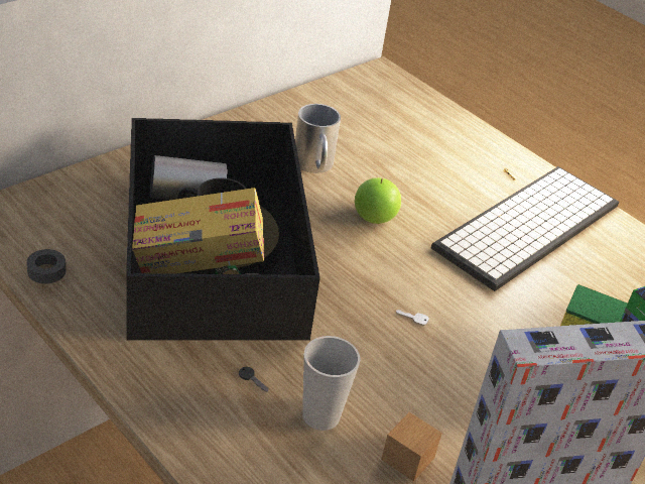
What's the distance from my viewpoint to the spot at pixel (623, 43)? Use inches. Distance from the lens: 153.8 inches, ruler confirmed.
153.8

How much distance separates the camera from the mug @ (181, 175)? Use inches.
62.4

